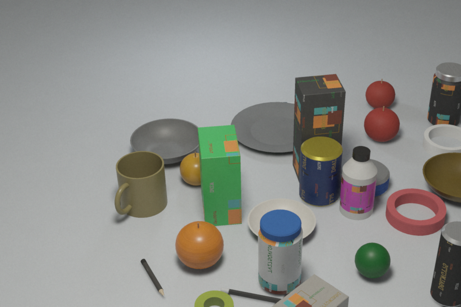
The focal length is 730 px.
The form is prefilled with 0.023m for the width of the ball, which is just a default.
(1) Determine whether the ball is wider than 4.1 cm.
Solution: yes
